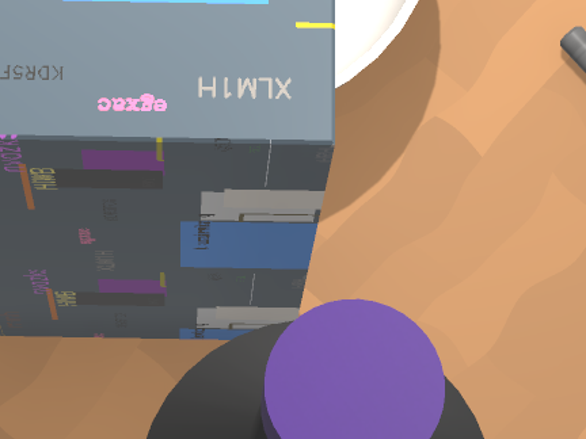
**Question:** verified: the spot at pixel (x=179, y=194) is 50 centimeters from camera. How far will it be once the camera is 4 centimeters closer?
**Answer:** 46 centimeters

